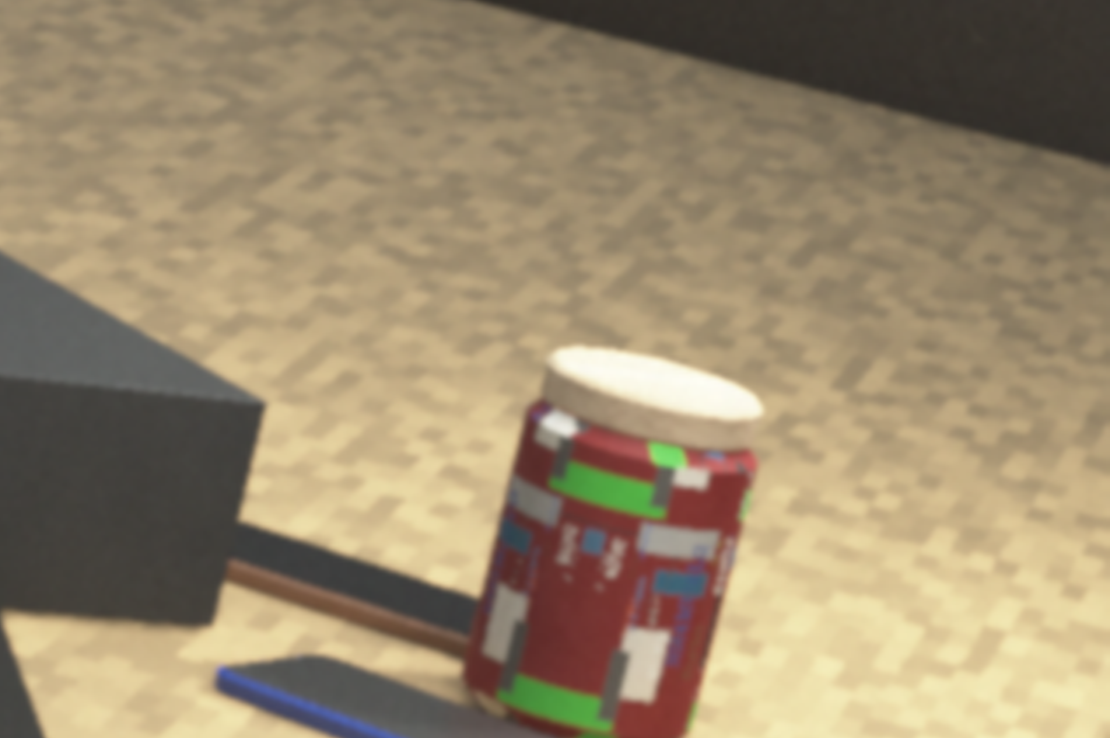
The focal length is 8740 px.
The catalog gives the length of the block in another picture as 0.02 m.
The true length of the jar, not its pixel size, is 0.13 m.
